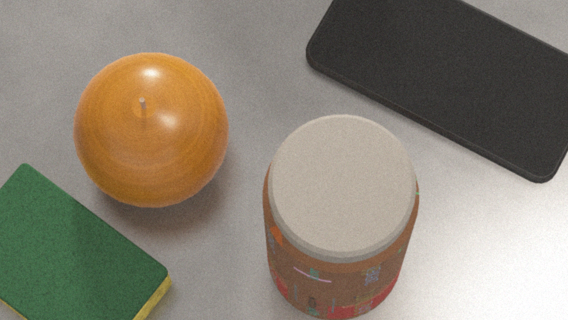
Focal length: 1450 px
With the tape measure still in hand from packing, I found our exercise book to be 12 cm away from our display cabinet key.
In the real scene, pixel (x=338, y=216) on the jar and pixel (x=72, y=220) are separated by 17 cm, point to point.
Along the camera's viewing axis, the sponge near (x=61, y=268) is 72 cm out.
